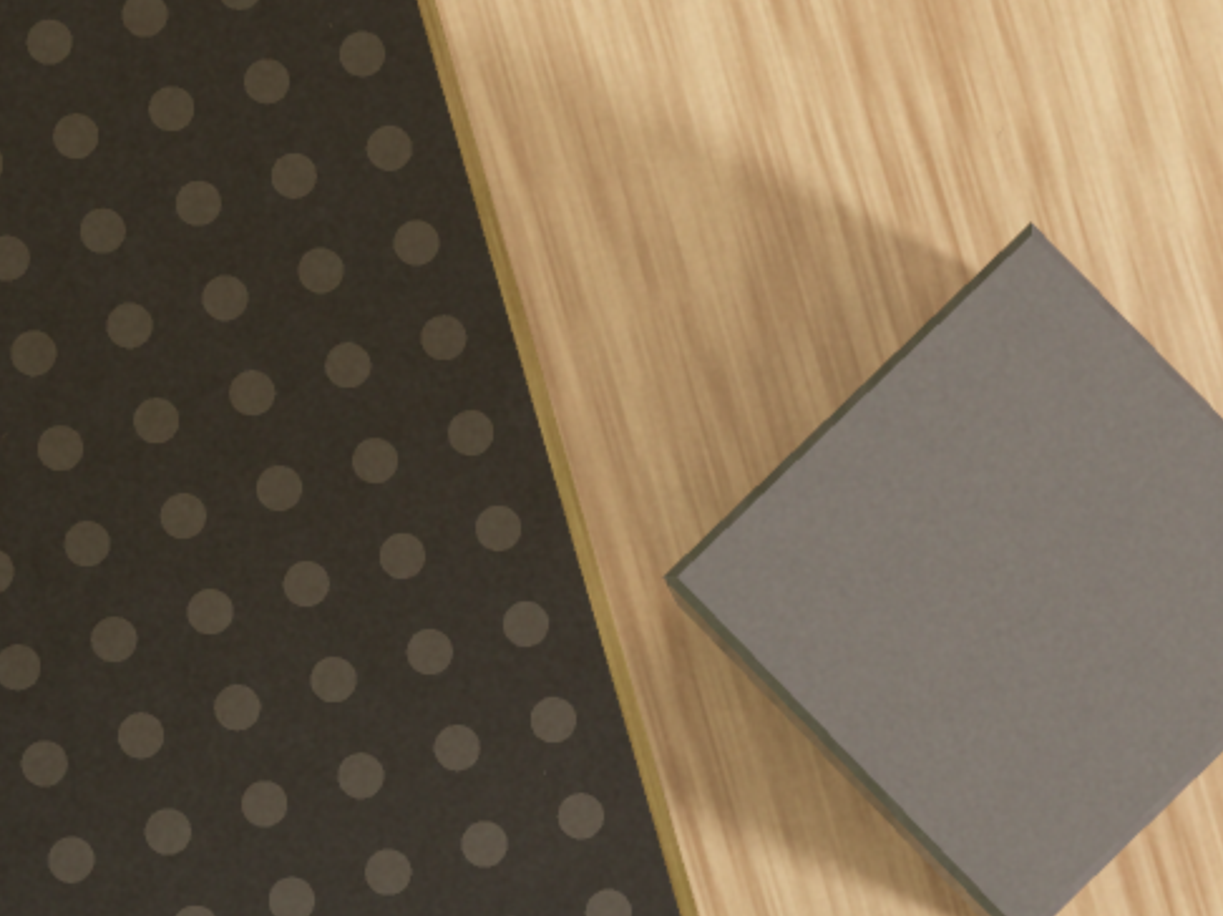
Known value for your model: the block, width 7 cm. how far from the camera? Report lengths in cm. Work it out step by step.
True span = 7.0 cm (from the question)
Endpoints: (835, 768), (1210, 406)
Apparent span = sqrt((1210 - 835)**2 + (768 - 406)**2) = 521 px
Focal length ~ 4390 px
Depth = focal length * true span / apparent span = 4390 * 7.0 / 521 = 59.0 cm
